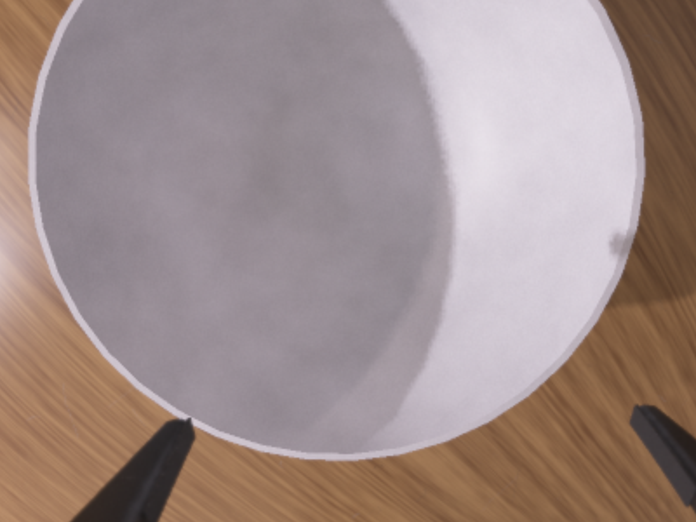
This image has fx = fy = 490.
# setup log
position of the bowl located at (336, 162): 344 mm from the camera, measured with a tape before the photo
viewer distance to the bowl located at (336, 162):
344 mm.
